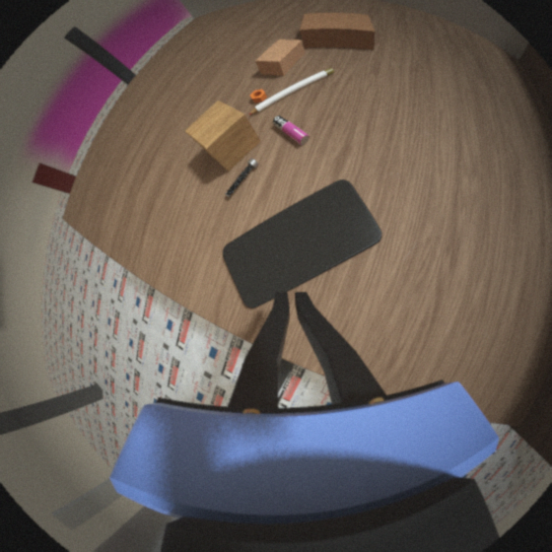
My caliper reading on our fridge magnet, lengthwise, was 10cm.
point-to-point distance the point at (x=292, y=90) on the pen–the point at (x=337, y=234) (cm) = 21
